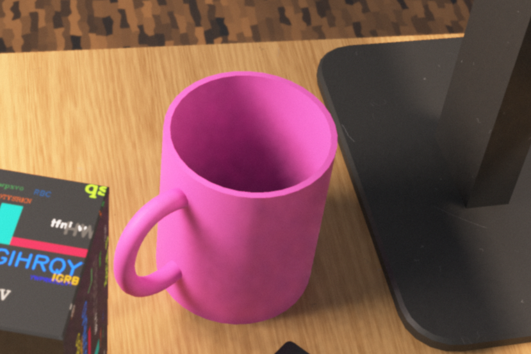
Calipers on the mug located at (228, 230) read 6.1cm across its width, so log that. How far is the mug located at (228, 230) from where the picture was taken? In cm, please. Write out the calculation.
Actual size ≈ 6.1 cm (from the question)
Edges: (161, 172), (321, 222)
Size in pixels = sqrt((321 - 161)^2 + (222 - 172)^2) = 168 px
Focal length ≈ 1200 px
Depth = focal length * actual size / size in pixels = 1200 * 6.1 / 168 = 43.6 cm
